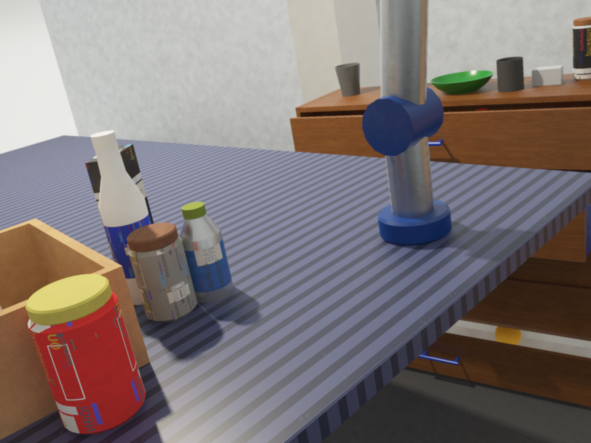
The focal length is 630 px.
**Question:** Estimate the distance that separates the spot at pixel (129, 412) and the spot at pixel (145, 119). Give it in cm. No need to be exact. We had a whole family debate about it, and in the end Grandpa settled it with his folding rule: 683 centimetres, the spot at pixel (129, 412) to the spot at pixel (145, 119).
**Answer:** 683 centimetres

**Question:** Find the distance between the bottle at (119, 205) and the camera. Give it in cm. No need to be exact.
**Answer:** Approximately 109 centimetres

